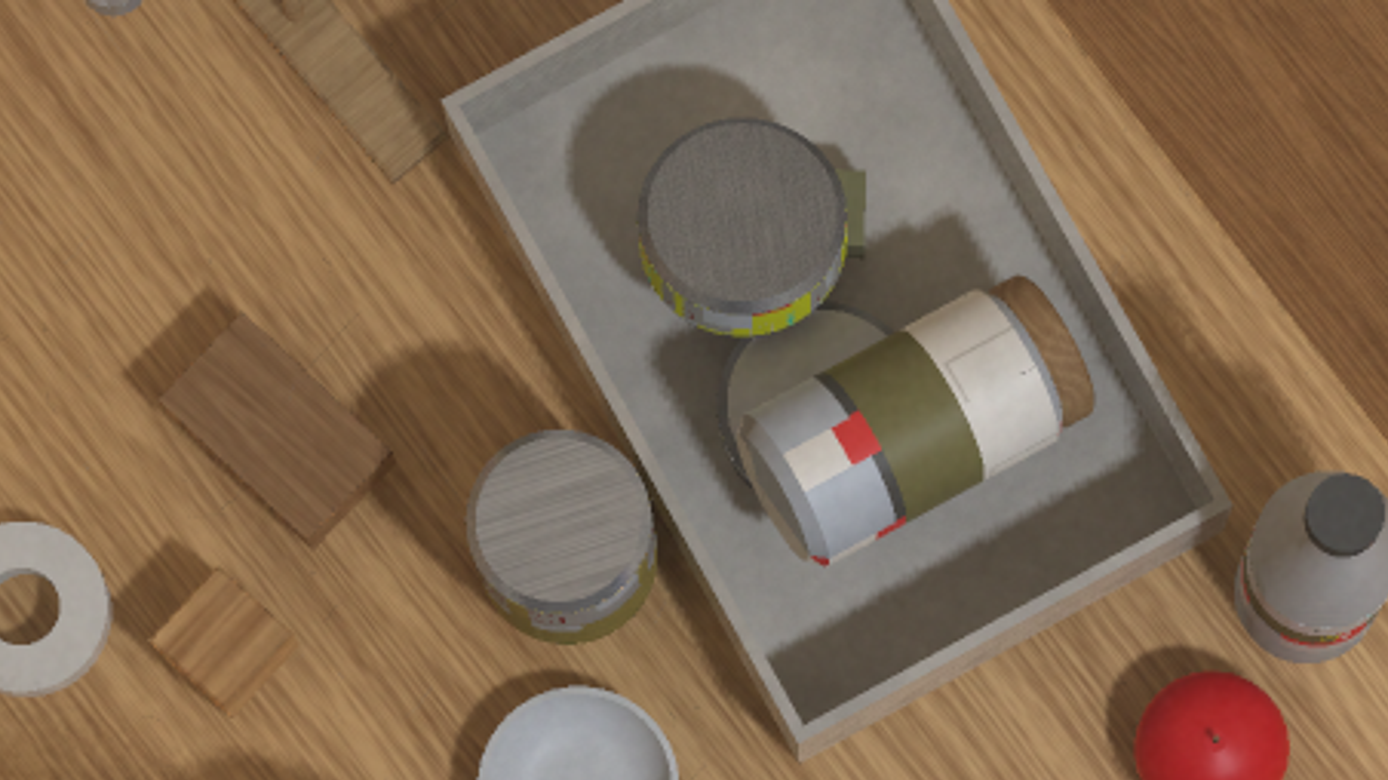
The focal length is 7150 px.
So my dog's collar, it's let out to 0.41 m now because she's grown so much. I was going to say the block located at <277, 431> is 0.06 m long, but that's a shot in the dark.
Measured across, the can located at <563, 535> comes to 0.07 m.
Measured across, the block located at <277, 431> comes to 0.05 m.
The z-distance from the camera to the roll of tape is 2.94 m.
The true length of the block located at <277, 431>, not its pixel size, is 0.09 m.
